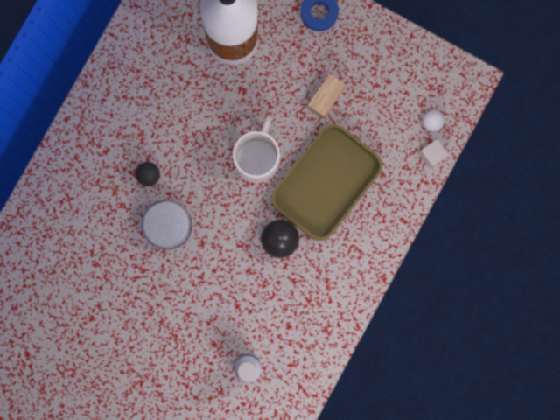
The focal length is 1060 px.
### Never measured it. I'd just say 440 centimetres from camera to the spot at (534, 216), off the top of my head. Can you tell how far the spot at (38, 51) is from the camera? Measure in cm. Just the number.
178

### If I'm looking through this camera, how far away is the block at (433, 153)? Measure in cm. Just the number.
182

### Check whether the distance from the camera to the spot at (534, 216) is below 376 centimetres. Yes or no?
Yes.

